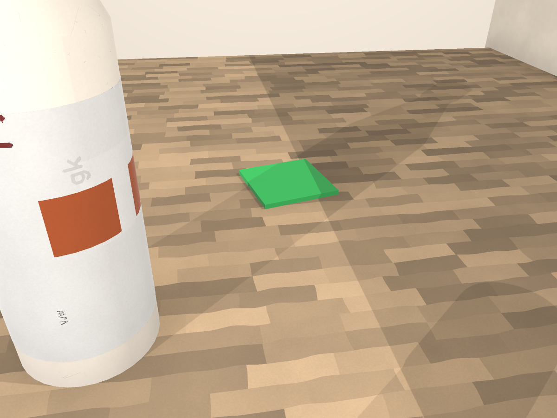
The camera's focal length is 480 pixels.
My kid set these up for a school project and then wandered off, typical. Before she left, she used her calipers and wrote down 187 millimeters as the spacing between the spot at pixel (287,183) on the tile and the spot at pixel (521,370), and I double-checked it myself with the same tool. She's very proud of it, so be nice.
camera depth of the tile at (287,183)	338 millimeters
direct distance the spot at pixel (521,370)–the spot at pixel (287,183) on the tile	187 millimeters
